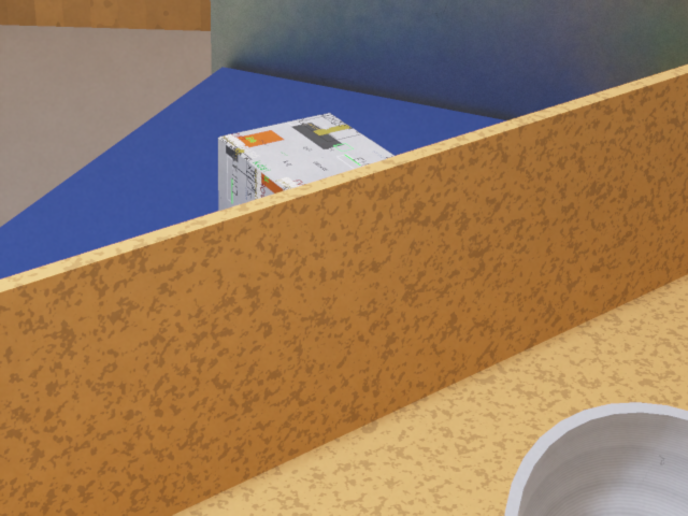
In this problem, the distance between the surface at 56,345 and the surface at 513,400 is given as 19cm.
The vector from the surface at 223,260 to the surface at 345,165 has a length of 13.7cm.
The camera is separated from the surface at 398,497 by 40.8cm.
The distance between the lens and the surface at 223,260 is 36.3cm.
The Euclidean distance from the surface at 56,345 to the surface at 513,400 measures 19cm.
